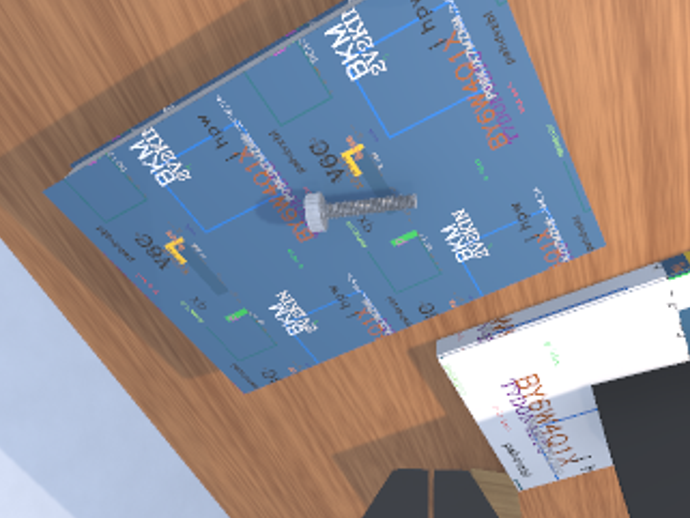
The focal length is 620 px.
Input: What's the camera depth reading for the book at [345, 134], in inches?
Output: Around 9 inches.
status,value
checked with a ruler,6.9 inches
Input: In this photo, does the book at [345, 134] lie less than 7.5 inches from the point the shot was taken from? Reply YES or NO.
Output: YES.
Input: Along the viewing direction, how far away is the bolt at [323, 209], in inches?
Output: Around 7.1 inches.
